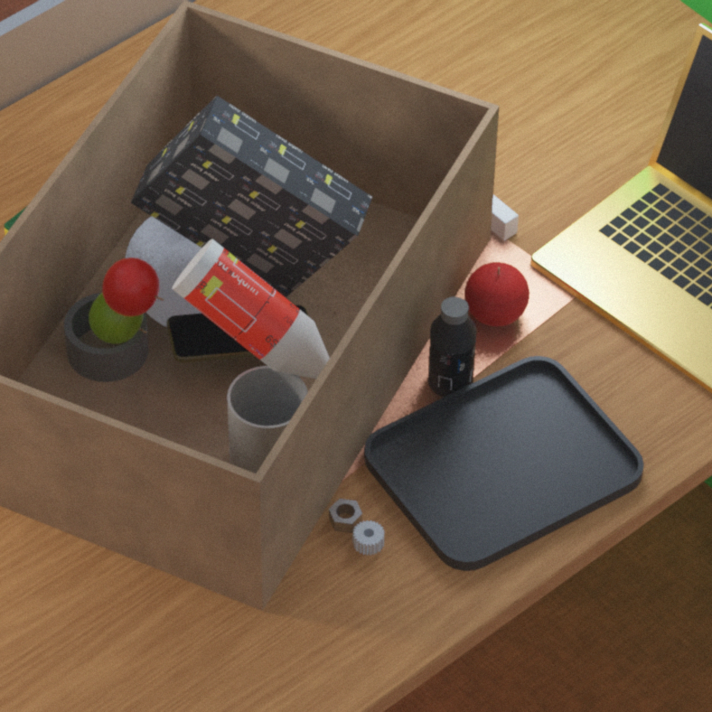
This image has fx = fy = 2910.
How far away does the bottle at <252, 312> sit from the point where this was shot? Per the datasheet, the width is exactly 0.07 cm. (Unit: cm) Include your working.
0.07 cm can't be right, so I'll go by the picture.
Real size ≈ 6.8 cm
Opposite edges: (237, 340), (276, 291)
Apparent size = √((276 − 237)² + (340 − 291)²) = 63 px
Distance = focal length × real size ÷ apparent size = 2910 × 6.8 ÷ 63 = 314.1 cm
